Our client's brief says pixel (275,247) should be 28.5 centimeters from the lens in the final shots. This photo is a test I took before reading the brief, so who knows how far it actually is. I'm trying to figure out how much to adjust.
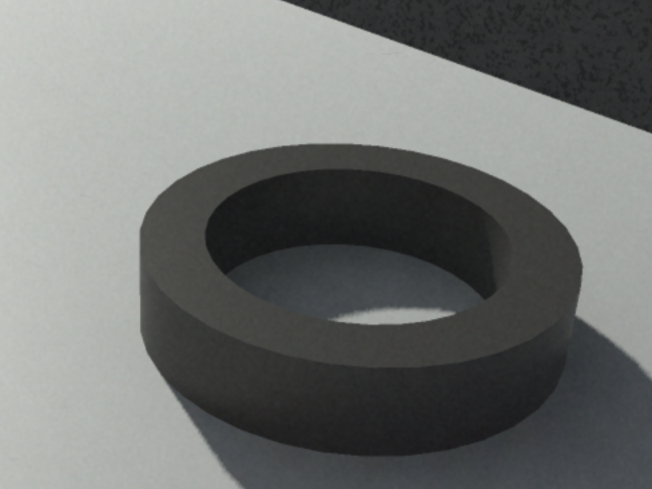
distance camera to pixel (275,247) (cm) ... 34.5
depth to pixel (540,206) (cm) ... 32.8
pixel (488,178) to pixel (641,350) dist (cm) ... 6.1
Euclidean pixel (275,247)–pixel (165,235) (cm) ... 5.1
